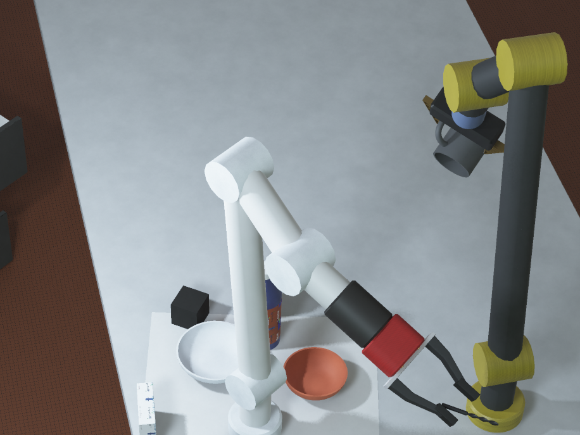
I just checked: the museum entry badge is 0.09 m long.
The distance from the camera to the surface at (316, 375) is 2.77 m.
